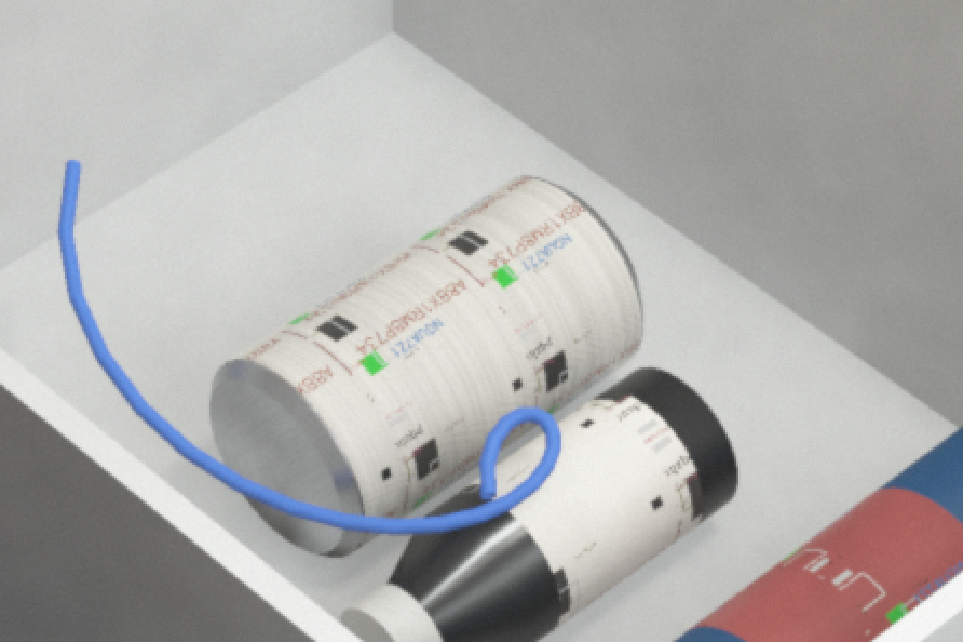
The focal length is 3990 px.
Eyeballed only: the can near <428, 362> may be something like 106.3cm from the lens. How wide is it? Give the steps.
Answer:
Distance from the camera ≈ 116.4 cm
Endpoints: (369, 270), (483, 448)
Size in the image = √((483 − 369)² + (448 − 270)²) = 211 px
Physical size = distance from the camera × size in the image ÷ focal length = 116.4 × 211 ÷ 3990 = 6.2 cm
